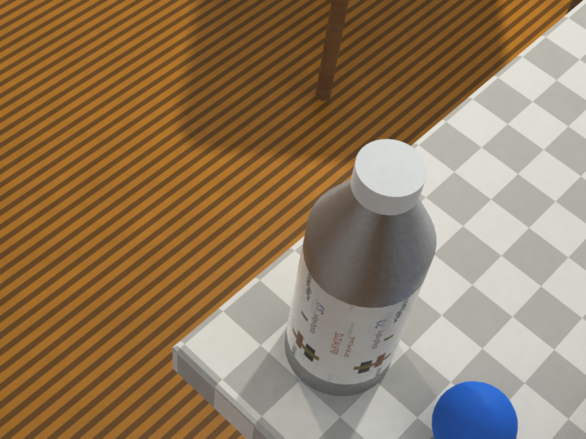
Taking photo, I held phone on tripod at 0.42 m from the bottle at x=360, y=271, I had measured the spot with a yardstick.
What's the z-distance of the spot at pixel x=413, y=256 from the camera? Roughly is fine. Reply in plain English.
0.42 m from the camera.
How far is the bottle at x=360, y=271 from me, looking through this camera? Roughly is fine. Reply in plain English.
You said it's 0.42 m.
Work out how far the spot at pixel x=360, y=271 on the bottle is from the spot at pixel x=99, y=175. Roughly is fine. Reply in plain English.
It comes to 1.25 m.
